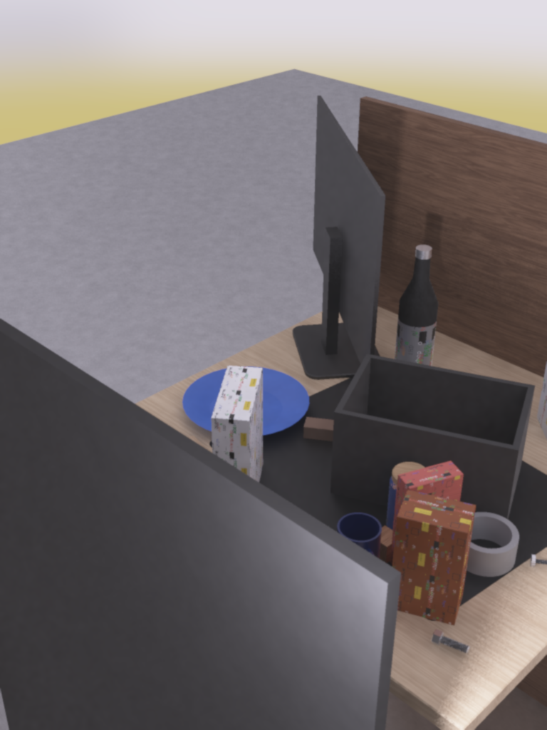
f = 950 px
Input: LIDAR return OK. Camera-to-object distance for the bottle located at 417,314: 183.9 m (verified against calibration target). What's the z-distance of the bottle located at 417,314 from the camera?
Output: Roughly 183.9cm. The 183.9 m figure must have the wrong number or unit.
